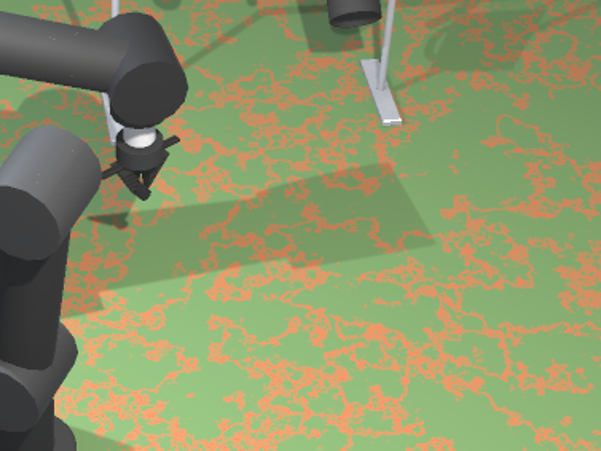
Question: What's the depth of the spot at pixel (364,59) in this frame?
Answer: 10.2 ft

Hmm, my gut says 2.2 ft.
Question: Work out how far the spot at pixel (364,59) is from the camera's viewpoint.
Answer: 10.2 ft

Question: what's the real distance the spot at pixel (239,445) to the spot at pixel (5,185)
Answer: 2 ft

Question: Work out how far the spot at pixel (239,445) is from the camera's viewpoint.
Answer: 8.2 ft

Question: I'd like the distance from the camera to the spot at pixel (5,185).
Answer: 6.7 ft

